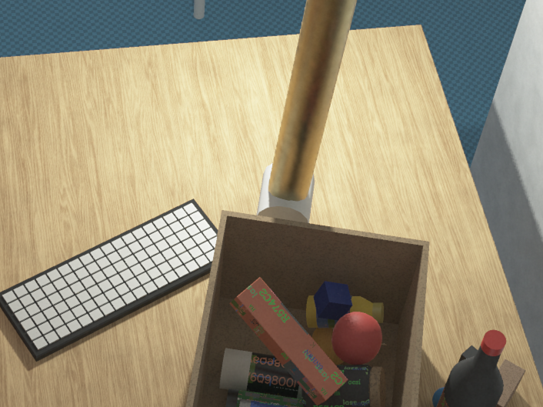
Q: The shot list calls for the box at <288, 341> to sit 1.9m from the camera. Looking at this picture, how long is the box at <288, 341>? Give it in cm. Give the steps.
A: Distance from the camera ≈ 179.2 cm
Opposite edges: (244, 290), (333, 393)
Apparent size = √((333 - 244)² + (393 - 290)²) = 136 px
Focal length ≈ 1330 px
Physical size = distance from the camera × apparent size / focal length = 179.2 × 136 / 1330 = 18.3 cm
